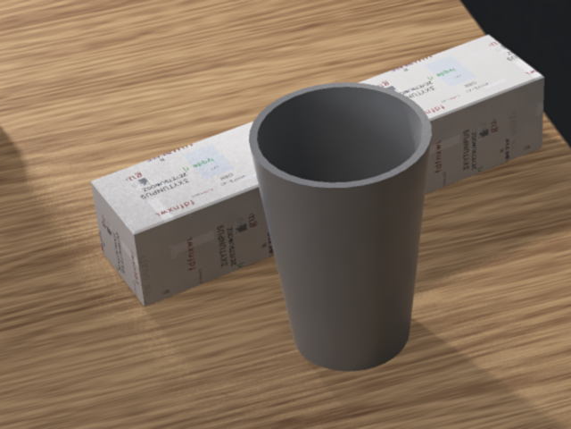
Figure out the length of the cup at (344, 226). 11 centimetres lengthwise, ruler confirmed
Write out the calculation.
Actual size ≈ 11.0 cm, as given
No estimate is needed, so the answer is 11.0 cm.
